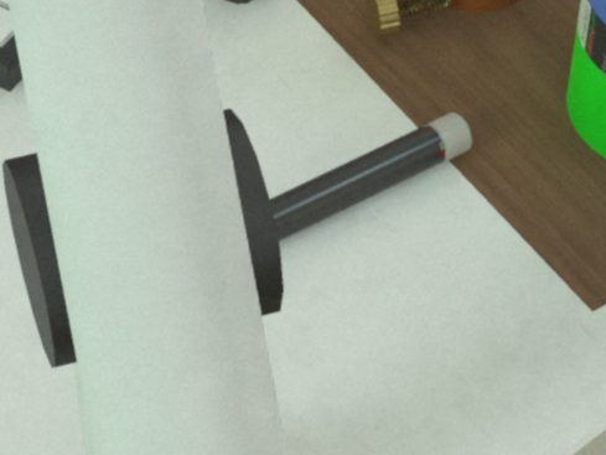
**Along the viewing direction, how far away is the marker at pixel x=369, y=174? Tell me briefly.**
Close to 756mm.

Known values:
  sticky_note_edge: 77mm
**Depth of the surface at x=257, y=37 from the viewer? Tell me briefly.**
It's roughly 823mm from the lens.

